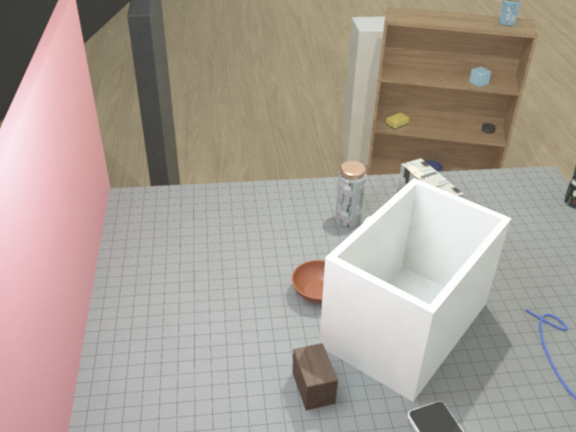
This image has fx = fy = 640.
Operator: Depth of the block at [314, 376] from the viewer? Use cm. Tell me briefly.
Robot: Roughly 106.4 cm.
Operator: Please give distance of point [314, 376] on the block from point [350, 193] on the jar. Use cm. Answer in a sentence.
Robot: It comes to 48.1 cm.
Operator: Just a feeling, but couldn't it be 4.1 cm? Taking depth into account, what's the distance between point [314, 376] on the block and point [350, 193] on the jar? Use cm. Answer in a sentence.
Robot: It comes to 48.1 cm.
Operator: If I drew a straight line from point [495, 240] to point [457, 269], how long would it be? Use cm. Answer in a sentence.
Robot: They're about 17.3 cm apart.
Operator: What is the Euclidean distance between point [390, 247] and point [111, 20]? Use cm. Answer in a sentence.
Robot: It's about 424.7 cm.
